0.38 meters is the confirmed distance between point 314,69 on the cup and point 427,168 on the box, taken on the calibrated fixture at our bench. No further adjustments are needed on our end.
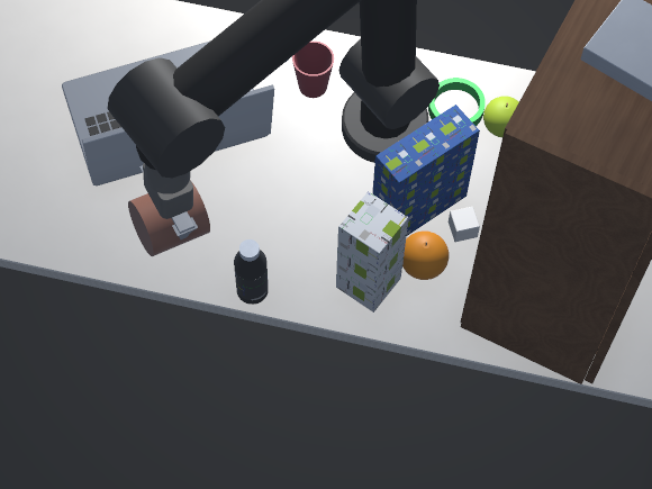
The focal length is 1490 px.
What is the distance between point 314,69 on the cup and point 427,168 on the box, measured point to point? 0.38 meters
